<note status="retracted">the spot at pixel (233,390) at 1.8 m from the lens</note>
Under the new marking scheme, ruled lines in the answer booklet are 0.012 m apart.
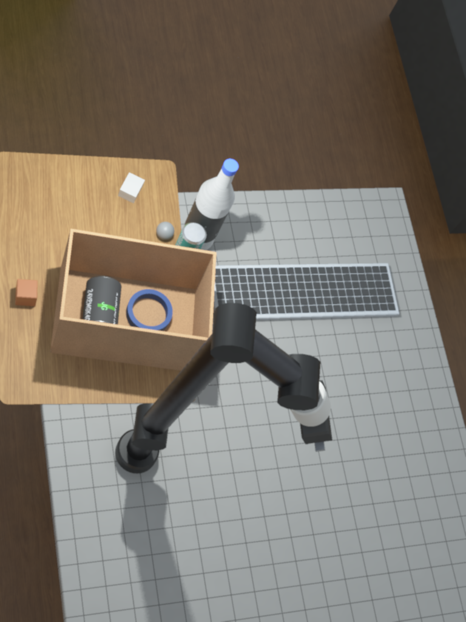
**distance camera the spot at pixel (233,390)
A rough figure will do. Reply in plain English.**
About 2.3 m.

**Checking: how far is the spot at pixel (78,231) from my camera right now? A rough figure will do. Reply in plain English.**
I'd estimate 2.2 m.

